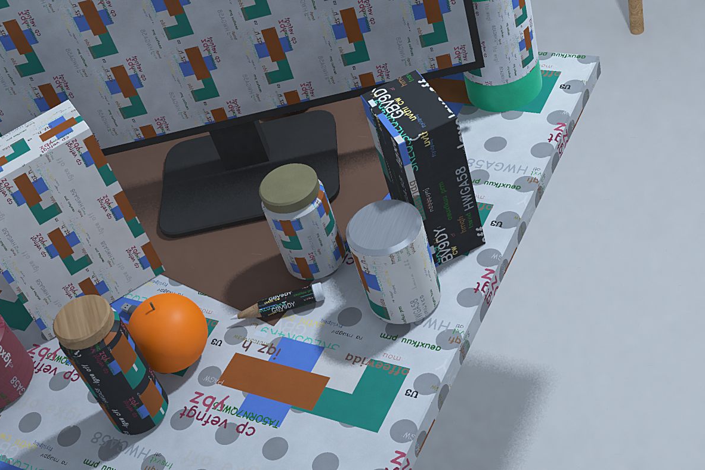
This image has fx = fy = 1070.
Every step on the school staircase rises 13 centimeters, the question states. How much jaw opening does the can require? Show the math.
Distance ≈ 102.8 cm
Edges: (358, 273), (430, 249)
Apparent size = sqrt((430 - 358)^2 + (273 - 249)^2) = 76 px
Physical size = distance * apparent size / focal length = 102.8 * 76 / 1070 = 7.3 cm
